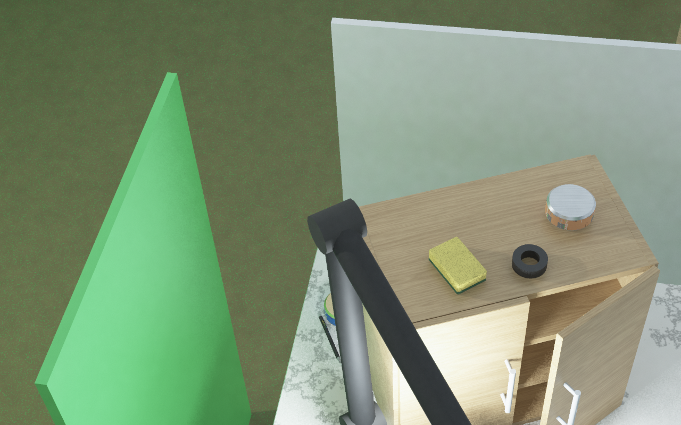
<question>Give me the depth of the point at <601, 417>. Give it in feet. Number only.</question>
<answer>6.9</answer>
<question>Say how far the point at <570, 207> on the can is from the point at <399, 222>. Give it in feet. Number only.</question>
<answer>1</answer>
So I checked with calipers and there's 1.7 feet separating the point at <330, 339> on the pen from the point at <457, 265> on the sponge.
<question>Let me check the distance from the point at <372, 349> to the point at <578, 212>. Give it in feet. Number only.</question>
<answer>1.5</answer>
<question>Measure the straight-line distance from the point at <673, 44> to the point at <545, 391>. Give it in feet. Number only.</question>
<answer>2.4</answer>
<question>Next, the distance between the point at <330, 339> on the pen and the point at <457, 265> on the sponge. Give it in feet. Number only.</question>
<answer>1.7</answer>
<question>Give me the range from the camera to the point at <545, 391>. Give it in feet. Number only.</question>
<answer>6.6</answer>
